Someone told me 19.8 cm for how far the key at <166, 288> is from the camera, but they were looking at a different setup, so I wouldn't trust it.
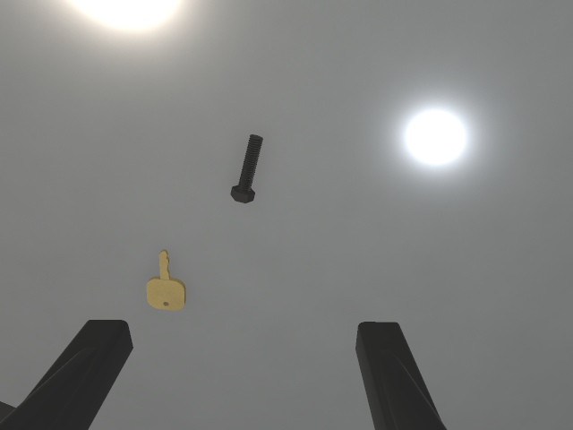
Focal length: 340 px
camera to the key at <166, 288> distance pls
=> ~23.9 cm
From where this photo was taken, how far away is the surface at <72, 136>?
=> ~19.6 cm
